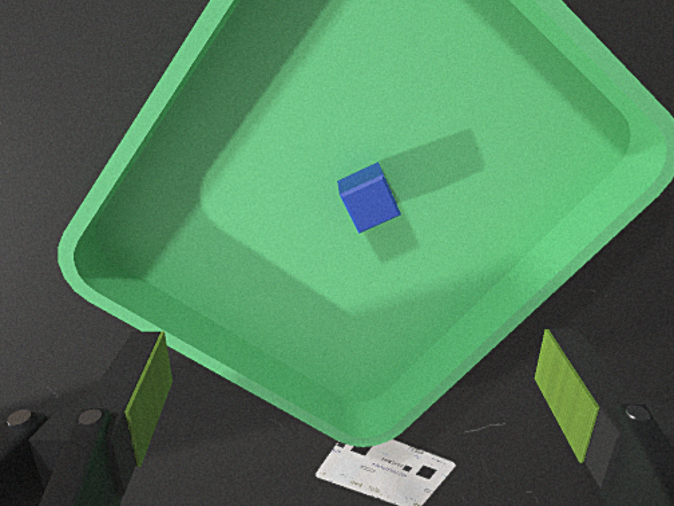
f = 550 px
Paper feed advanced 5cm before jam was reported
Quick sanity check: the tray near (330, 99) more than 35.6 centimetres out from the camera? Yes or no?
No

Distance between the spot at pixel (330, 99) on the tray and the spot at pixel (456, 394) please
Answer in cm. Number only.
20.8

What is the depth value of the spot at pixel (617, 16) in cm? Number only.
26.4

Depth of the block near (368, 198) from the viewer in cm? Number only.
26.9

